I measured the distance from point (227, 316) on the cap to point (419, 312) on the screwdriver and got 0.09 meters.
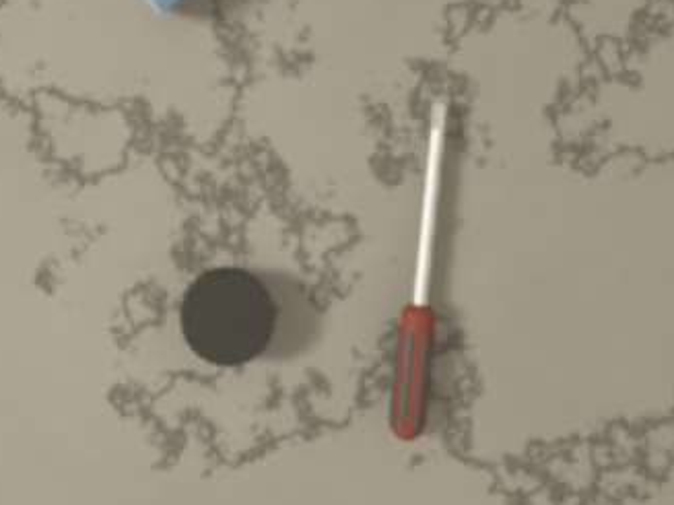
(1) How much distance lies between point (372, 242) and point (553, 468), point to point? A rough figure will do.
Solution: 0.14 meters
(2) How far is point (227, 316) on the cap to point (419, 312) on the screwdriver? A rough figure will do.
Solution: 0.09 meters
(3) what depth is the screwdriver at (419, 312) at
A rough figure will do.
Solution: 0.39 meters
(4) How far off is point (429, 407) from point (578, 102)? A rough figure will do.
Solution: 0.16 meters
